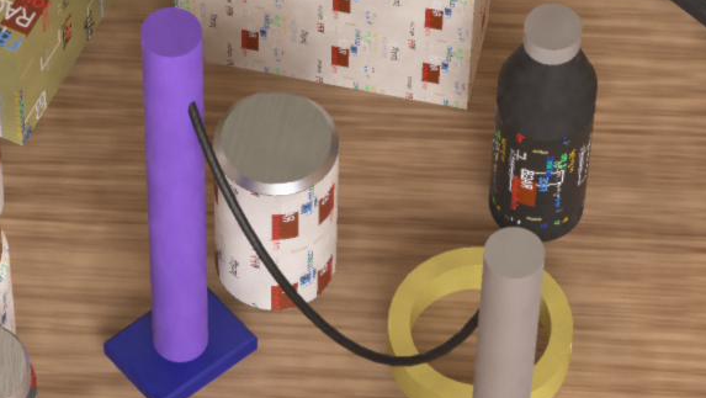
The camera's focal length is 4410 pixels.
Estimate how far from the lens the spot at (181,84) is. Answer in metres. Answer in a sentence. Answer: It's roughly 2.14 m from the lens.
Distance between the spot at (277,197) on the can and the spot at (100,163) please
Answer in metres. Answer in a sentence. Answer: My estimate is 0.18 m.
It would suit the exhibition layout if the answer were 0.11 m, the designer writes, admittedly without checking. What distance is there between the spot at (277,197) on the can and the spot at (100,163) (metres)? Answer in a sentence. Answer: They're about 0.18 m apart.
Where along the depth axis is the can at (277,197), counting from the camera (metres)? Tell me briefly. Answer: Maybe 2.3 m.
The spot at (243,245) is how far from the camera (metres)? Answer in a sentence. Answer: The camera is 2.35 m from the spot at (243,245).
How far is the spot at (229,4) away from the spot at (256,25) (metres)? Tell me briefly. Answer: Around 0.02 m, point to point.
